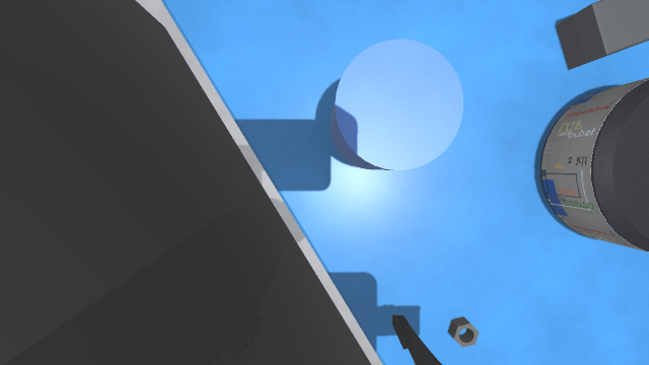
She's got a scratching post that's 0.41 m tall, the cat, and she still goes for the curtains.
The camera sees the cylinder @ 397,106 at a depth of 0.093 m.
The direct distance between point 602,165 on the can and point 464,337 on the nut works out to 0.112 m.
